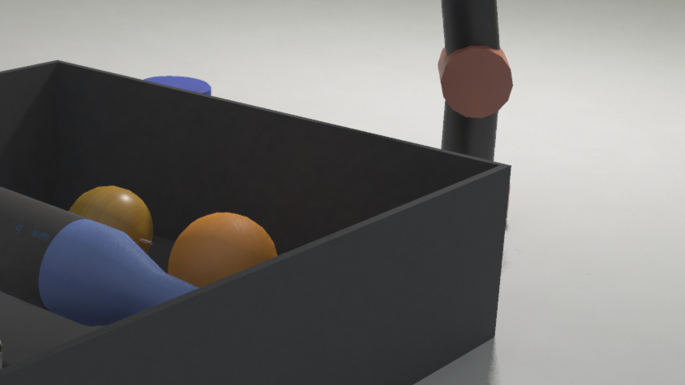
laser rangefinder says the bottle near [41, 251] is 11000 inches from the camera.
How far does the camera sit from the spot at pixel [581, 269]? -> 48.3 inches
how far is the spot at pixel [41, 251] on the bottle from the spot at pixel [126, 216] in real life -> 6.5 inches
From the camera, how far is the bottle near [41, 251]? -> Roughly 37.3 inches. The 11000 inches figure must have the wrong number or unit.
